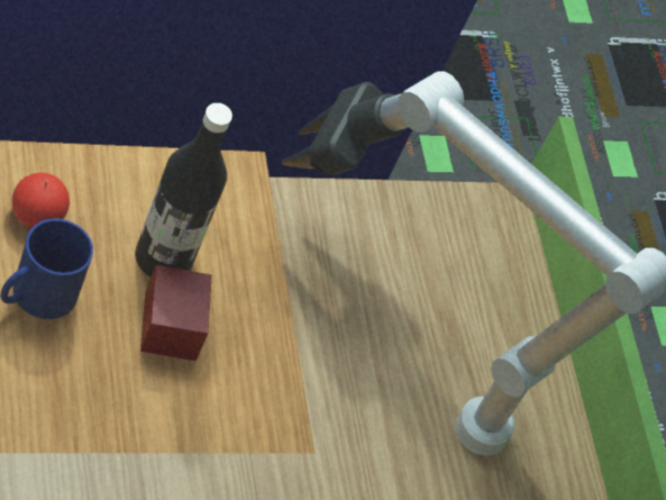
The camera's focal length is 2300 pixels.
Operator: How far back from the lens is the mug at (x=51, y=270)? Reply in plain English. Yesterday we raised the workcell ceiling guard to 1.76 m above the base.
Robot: The camera sees the mug at (x=51, y=270) at a depth of 2.86 m.
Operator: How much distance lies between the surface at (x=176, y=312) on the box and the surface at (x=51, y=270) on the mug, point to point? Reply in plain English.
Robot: As the crow flies, the surface at (x=176, y=312) on the box to the surface at (x=51, y=270) on the mug is 0.18 m.
